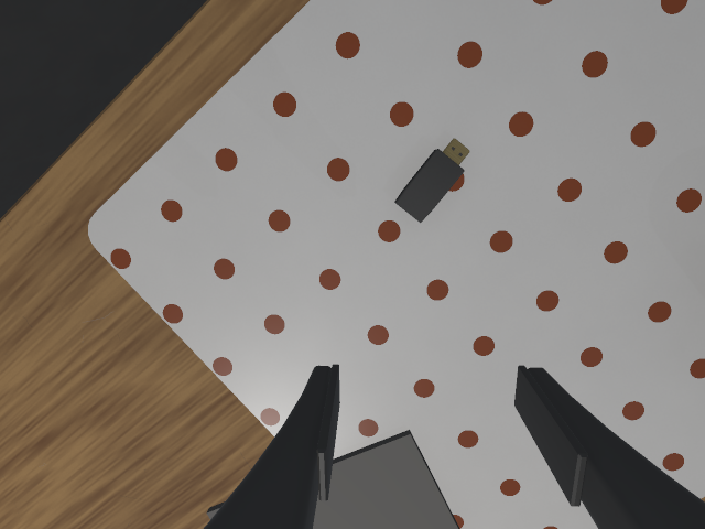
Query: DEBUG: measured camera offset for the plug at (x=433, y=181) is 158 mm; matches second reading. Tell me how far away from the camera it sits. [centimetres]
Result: 15.8 centimeters
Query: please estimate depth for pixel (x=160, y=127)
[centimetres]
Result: About 16.8 centimeters
